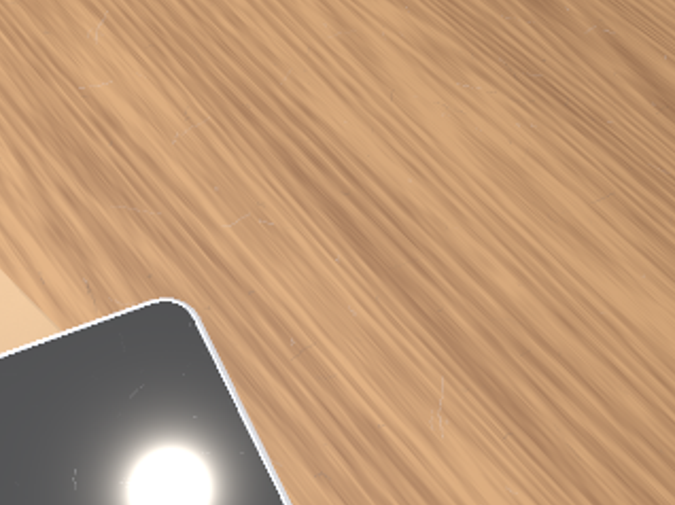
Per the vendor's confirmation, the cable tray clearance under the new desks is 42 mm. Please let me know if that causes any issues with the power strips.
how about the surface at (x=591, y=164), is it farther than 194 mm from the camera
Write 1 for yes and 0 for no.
1
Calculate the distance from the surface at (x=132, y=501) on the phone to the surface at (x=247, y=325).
58 mm.
